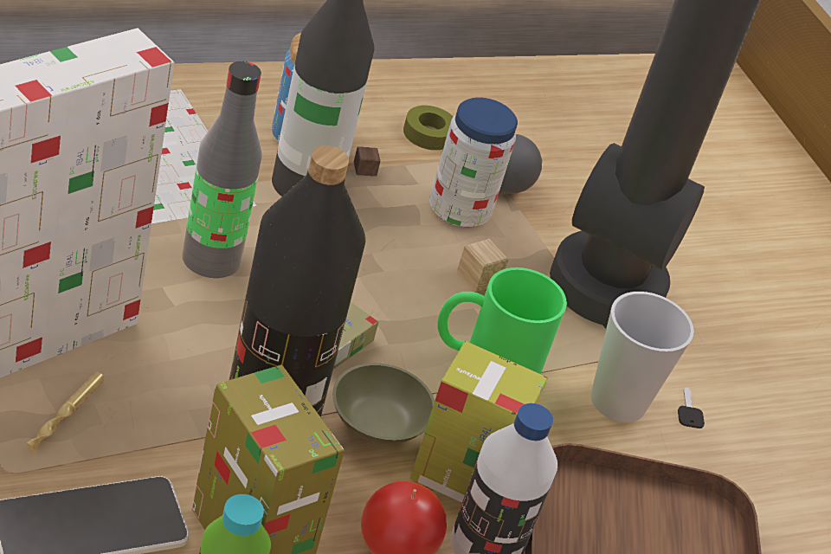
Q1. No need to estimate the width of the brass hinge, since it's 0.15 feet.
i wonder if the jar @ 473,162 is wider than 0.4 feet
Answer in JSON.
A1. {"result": false}

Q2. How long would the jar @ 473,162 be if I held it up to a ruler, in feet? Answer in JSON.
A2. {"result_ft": 0.5}

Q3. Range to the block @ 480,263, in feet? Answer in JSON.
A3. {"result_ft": 5.5}

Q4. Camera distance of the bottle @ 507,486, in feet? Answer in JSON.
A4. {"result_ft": 4.4}

